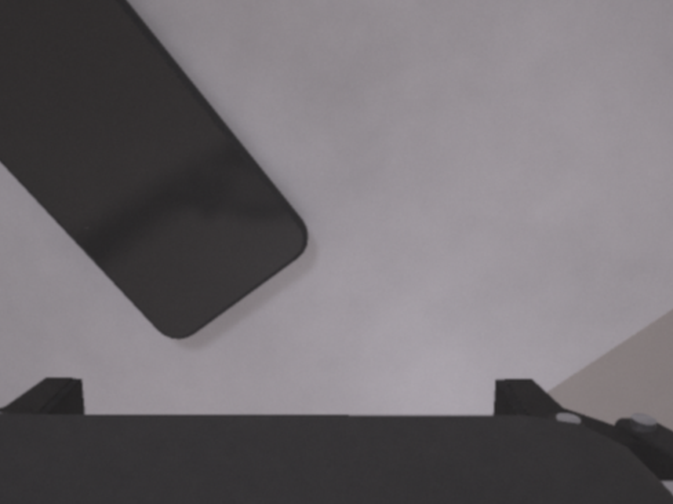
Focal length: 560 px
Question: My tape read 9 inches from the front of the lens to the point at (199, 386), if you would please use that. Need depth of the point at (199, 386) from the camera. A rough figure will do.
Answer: 9 inches.

